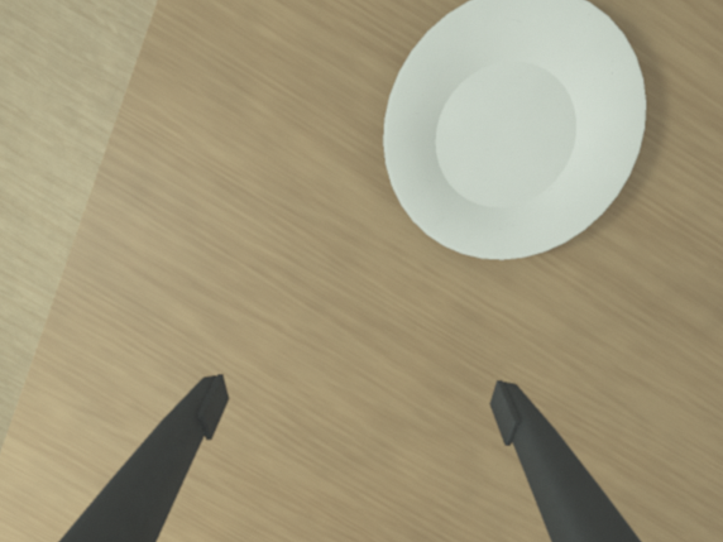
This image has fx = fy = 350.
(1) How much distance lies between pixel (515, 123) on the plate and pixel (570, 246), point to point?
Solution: It's about 105 mm.
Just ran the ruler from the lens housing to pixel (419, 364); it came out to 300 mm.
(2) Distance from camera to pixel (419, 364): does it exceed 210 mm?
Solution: Yes.
